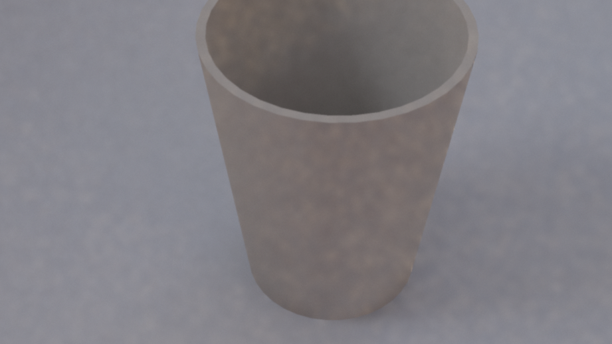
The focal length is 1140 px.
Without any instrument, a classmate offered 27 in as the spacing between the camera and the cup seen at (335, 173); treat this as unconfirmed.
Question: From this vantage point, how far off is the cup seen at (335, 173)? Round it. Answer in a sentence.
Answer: The cup seen at (335, 173) sits 13 in from the camera.

